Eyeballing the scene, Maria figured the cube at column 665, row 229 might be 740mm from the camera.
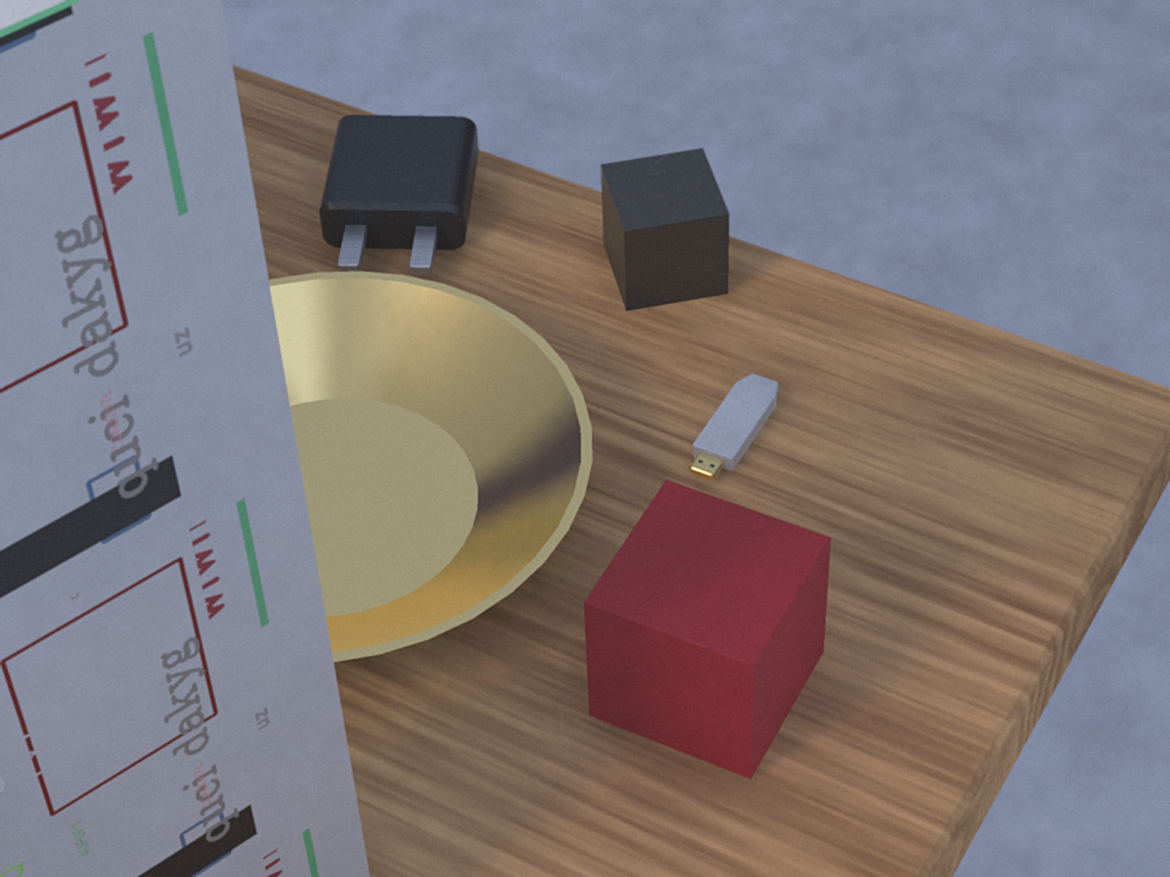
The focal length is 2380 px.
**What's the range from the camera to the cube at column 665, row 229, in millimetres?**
It's roughly 703mm from the lens.

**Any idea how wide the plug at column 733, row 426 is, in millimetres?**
About 14mm across.

